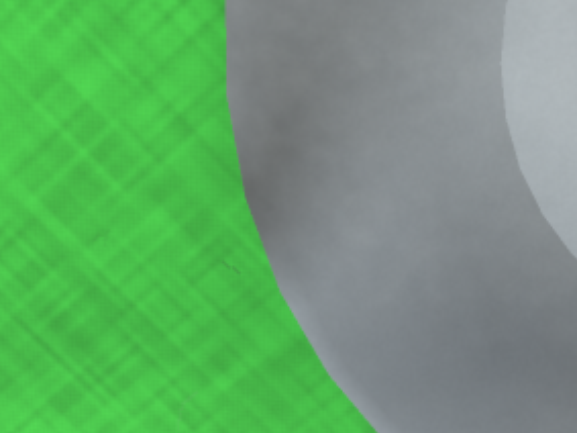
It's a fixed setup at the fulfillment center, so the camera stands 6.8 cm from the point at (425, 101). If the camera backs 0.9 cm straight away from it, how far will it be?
That would be 7.7 cm.
